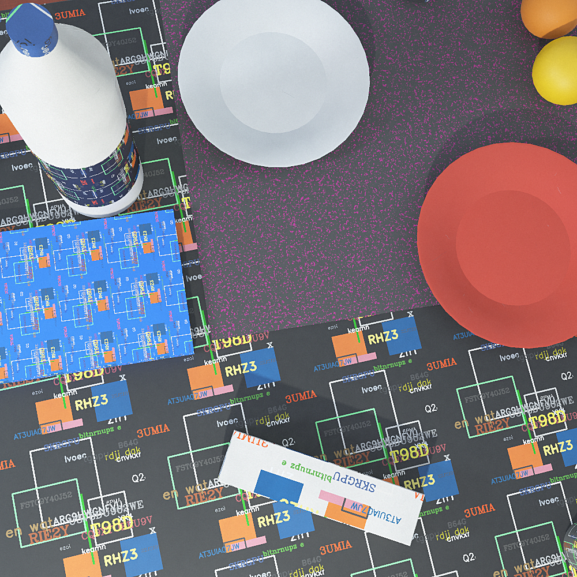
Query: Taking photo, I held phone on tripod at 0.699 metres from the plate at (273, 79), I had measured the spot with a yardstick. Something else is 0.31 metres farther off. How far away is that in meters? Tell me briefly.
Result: That comes to 1.009 metres.
